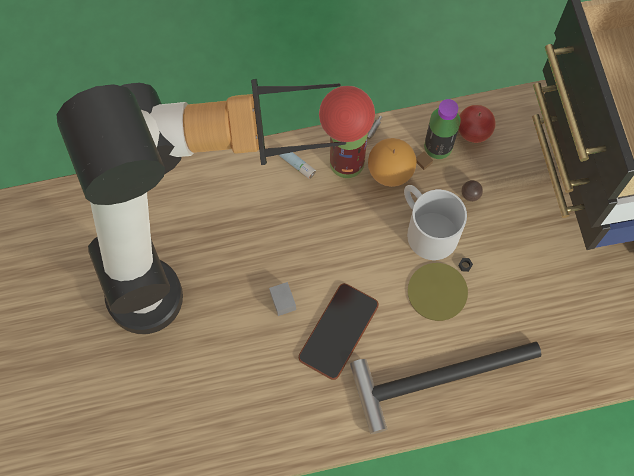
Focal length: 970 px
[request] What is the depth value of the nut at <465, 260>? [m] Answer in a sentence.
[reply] That's 1.55 metres.
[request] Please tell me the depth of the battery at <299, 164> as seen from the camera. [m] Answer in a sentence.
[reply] The depth is 1.59 metres.
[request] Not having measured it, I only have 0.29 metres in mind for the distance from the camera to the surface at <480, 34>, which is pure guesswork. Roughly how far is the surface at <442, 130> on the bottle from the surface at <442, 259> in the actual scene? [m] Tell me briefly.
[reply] Just about 0.21 metres.
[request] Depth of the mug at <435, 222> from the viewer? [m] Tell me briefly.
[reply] 1.57 metres.
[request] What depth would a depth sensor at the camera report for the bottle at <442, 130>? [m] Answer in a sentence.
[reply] It's roughly 1.52 metres from the lens.
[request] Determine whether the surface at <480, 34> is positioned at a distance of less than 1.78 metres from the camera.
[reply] No
